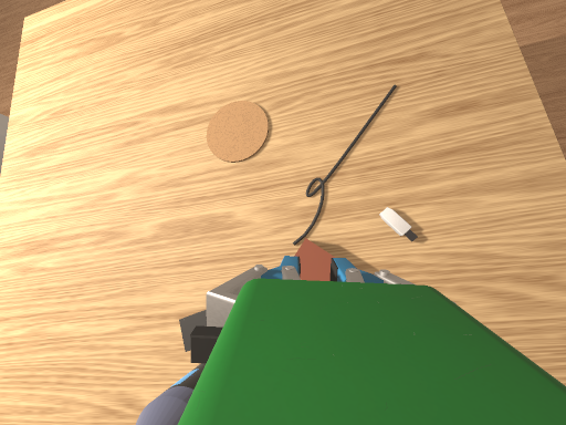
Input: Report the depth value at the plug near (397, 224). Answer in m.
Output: That's 0.276 m.
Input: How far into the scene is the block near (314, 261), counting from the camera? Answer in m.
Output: I'd say 0.272 m.
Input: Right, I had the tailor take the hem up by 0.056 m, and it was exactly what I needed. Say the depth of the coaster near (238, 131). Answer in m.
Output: Roughly 0.355 m.
